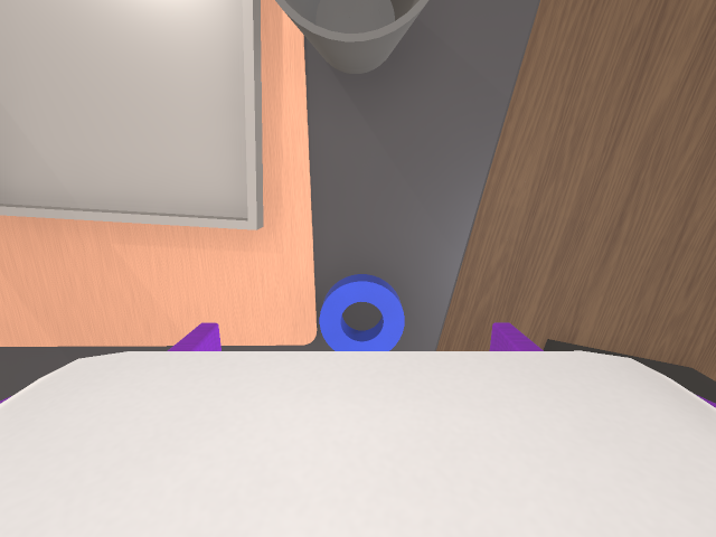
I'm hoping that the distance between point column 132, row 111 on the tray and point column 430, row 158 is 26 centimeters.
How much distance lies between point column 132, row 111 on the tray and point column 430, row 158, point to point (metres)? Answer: around 0.206 meters
